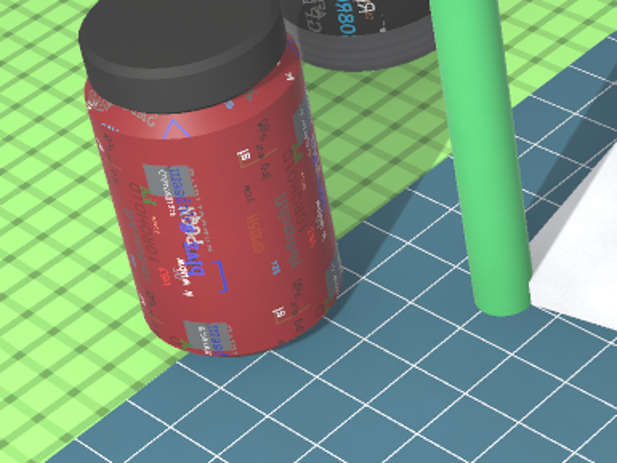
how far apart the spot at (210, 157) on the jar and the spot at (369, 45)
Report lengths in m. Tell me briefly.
approx 0.166 meters
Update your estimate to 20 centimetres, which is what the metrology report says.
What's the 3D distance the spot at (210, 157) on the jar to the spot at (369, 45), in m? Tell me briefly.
0.2 meters
